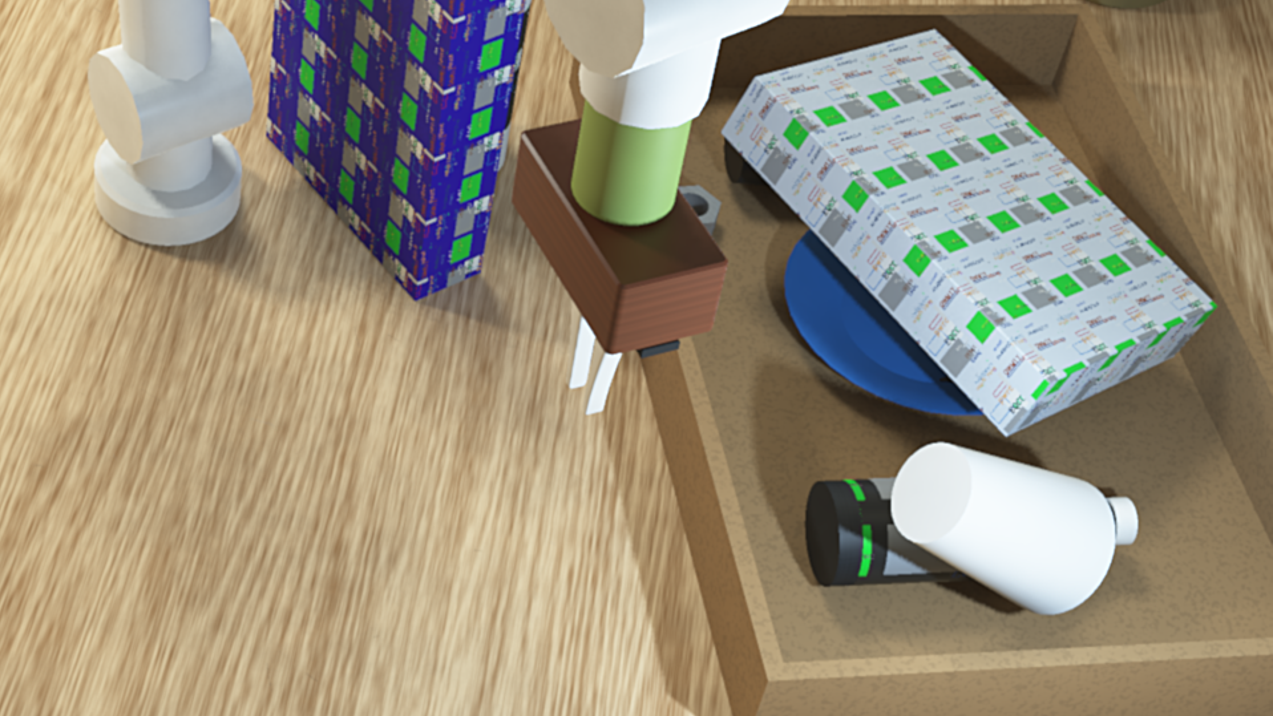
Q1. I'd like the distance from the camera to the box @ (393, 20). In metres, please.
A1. 1.46 m.

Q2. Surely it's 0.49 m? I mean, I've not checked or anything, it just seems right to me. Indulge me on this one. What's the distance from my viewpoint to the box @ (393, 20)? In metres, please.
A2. 1.46 m.

